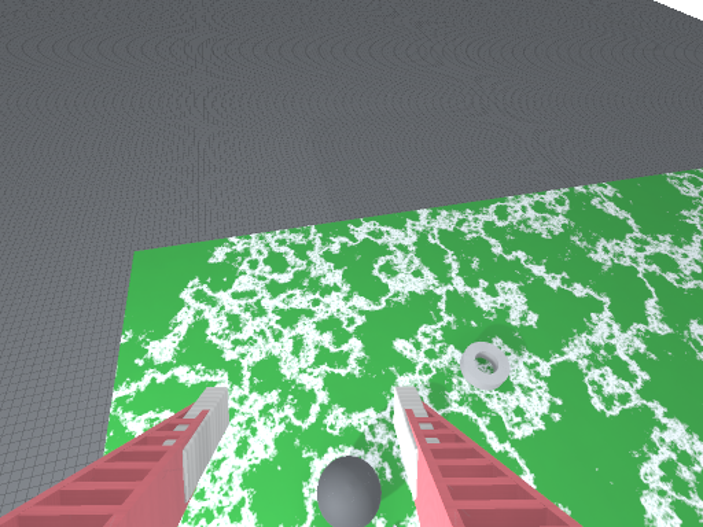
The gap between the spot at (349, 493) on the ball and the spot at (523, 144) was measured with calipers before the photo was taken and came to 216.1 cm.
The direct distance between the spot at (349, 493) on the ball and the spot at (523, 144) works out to 216.1 cm.
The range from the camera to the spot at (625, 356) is 53.4 cm.
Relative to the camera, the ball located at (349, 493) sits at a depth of 35.3 cm.
